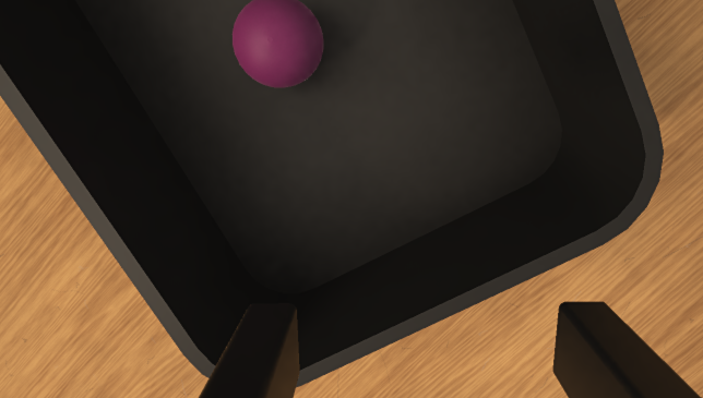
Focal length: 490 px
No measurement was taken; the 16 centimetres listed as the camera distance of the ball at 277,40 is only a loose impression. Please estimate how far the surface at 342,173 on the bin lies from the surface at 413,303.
9.2 centimetres
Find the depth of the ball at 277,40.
21.9 centimetres
